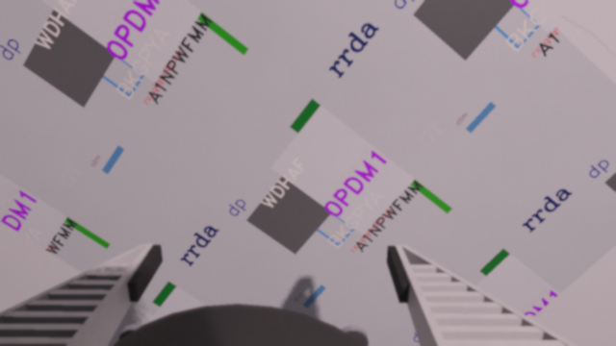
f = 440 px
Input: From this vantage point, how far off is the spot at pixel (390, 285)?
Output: Roughly 20.6 cm.
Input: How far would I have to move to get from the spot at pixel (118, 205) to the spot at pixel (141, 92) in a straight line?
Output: Roughly 5.2 cm.
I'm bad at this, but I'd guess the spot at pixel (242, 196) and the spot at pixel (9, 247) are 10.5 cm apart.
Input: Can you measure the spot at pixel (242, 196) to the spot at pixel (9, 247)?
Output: Roughly 11.3 cm.
